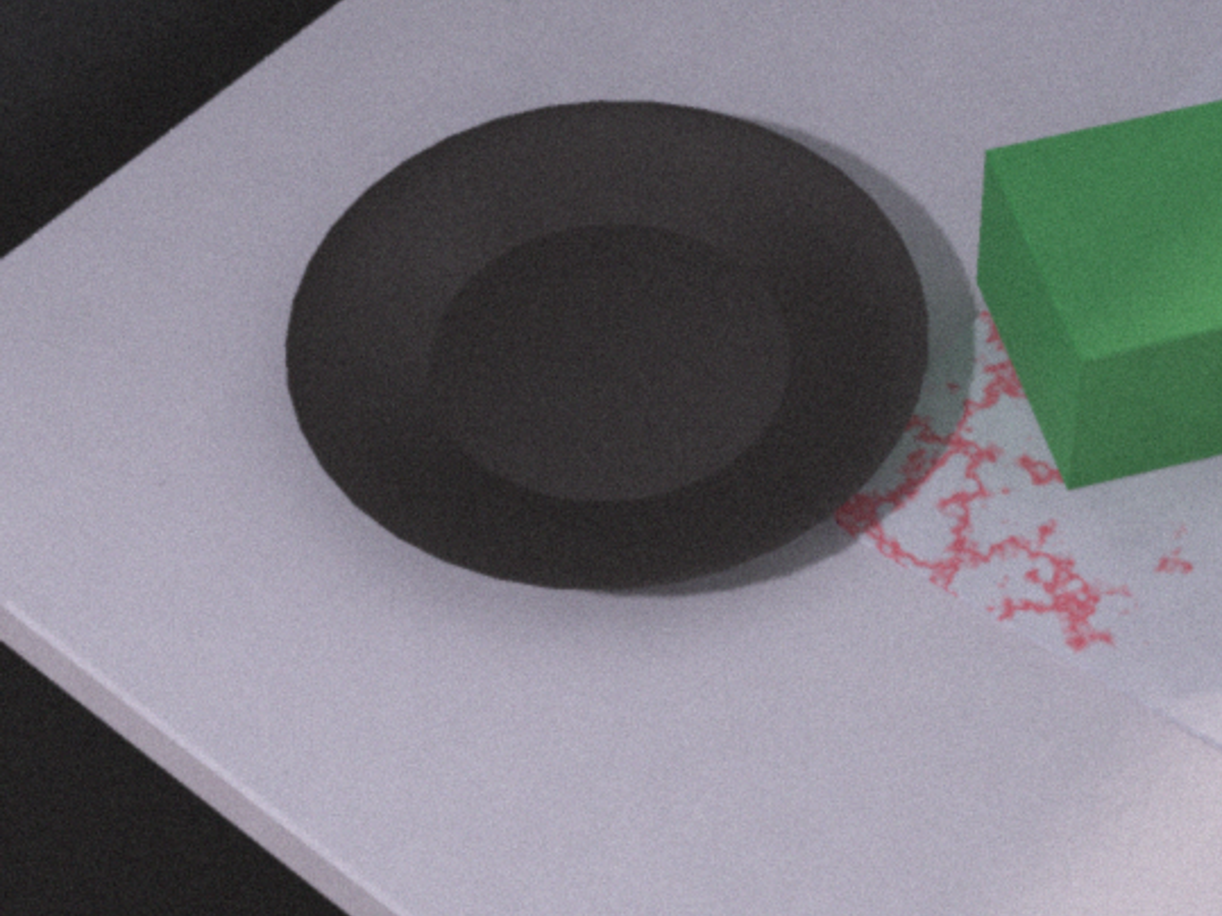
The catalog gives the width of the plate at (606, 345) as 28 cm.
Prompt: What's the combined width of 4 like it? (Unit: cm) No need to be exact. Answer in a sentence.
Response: That comes to 112 cm.

